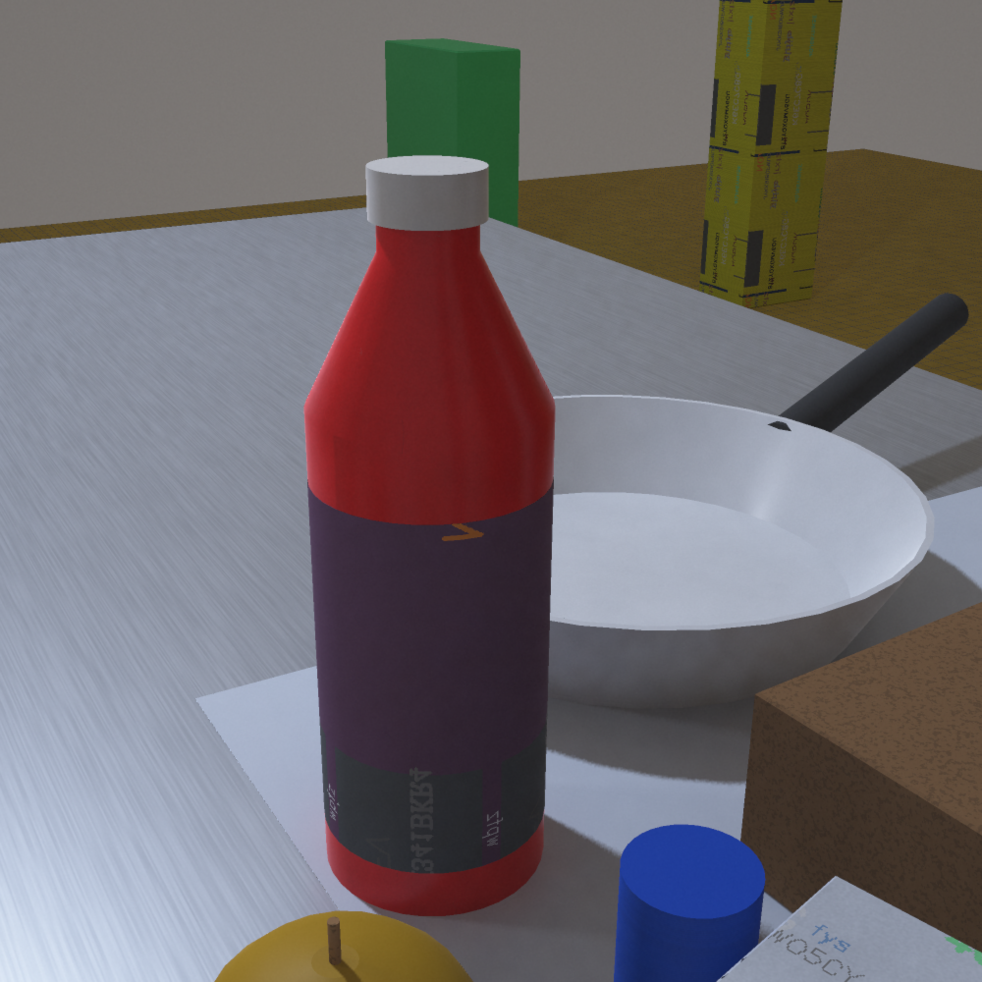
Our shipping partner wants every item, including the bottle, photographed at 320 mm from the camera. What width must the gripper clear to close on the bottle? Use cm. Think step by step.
Distance from the camera: about 34.4 cm
Edges: (311, 541), (552, 530)
Size in pixels = sqrt((552 - 311)^2 + (541 - 530)^2) = 241 px
Focal length: about 1310 px
Physical size = distance from the camera * size in pixels / focal length = 34.4 * 241 / 1310 = 6.3 cm
